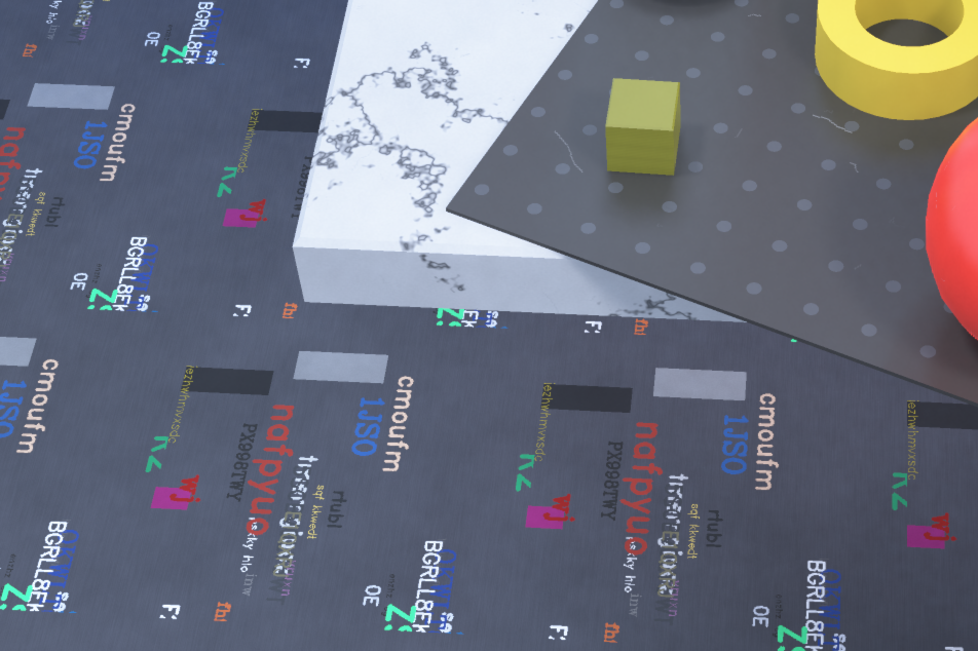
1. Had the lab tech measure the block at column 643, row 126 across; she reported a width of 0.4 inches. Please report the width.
0.4 inches
